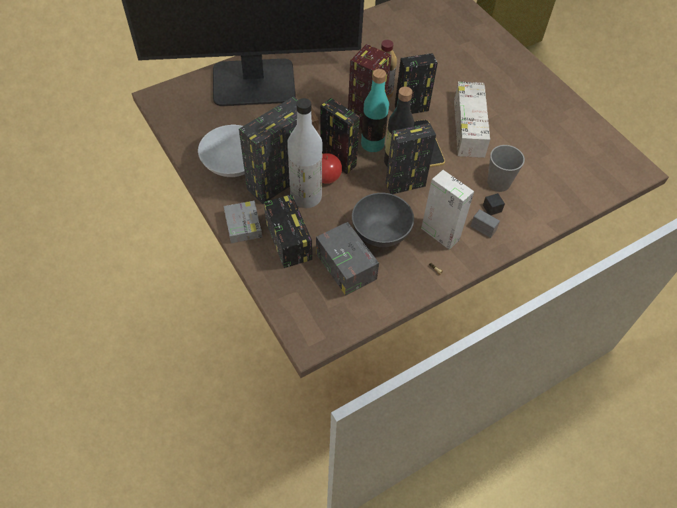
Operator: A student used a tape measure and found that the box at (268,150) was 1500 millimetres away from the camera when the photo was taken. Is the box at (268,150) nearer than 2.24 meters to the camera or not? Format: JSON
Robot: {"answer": true}
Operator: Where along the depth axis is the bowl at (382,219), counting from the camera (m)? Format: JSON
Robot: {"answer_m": 1.6}
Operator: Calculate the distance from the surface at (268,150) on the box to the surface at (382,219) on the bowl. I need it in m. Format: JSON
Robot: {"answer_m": 0.32}
